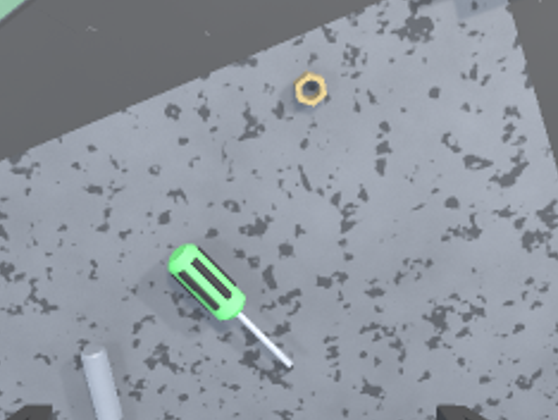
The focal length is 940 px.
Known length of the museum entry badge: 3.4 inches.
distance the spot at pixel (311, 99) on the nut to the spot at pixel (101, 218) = 4.4 inches
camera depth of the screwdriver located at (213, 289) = 16.9 inches
